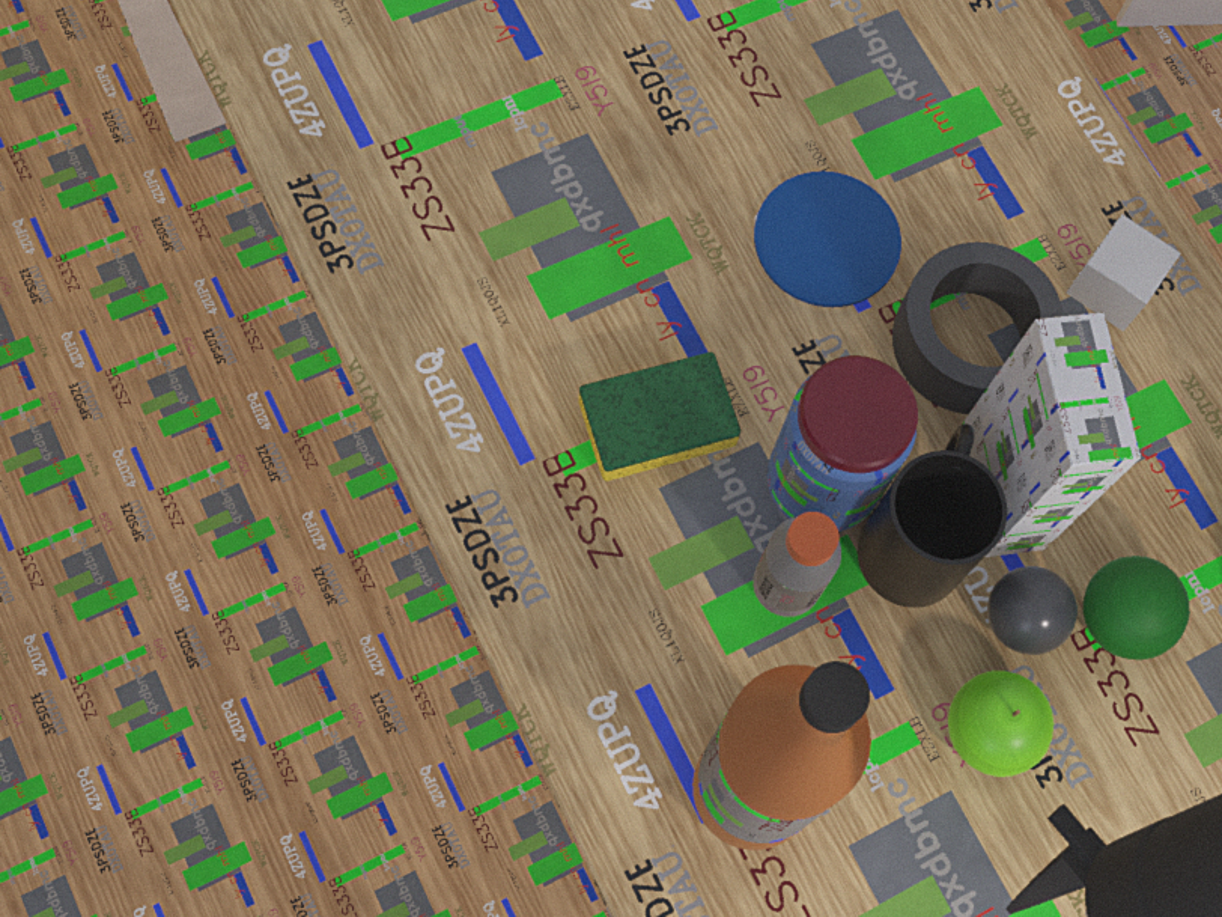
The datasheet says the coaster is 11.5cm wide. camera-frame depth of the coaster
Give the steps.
Actual span = 11.5 cm (your figure)
Edges: (754, 239), (900, 239)
Apparent span = 900 - 754 = 146 px
Focal length ≈ 1640 px
Distance from the camera = focal length · actual span / apparent span = 1640 · 11.5 / 146 = 129.2 cm
